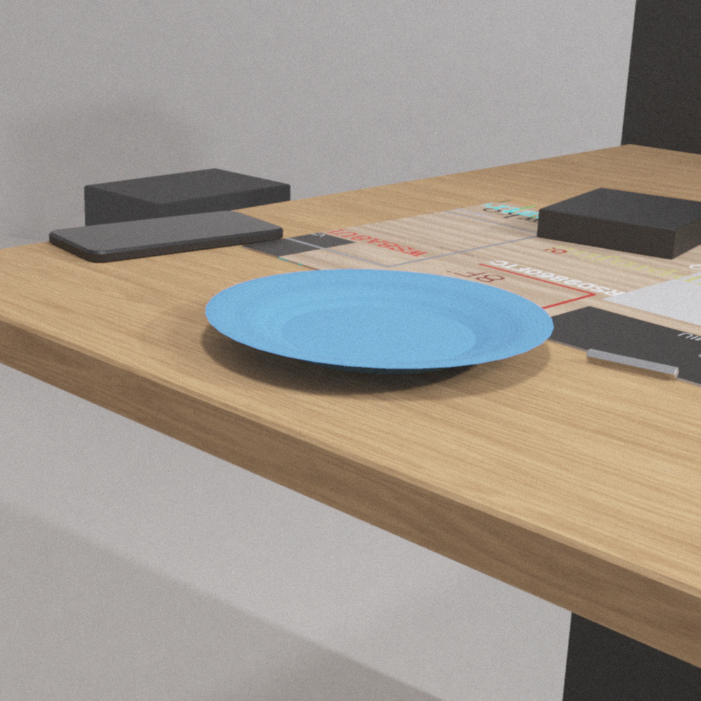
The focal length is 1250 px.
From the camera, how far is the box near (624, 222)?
Around 882 mm
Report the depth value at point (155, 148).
Around 4167 mm
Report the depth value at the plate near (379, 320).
Around 690 mm
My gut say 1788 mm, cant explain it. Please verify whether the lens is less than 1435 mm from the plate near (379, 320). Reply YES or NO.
YES
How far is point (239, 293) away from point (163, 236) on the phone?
Around 175 mm
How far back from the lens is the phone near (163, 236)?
Around 849 mm
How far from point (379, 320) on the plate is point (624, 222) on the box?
Around 272 mm
